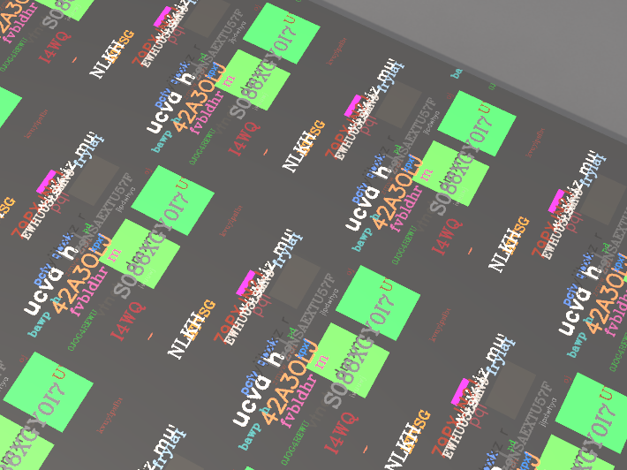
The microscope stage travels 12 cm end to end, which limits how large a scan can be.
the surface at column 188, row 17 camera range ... 35 cm
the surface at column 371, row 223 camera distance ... 33 cm
